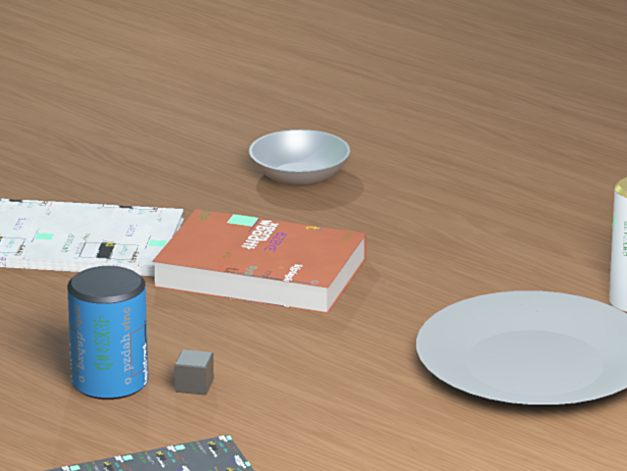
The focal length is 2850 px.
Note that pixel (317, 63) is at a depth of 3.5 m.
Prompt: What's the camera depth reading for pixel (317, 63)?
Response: 3.5 m

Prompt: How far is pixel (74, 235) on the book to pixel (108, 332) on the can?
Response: 0.35 m

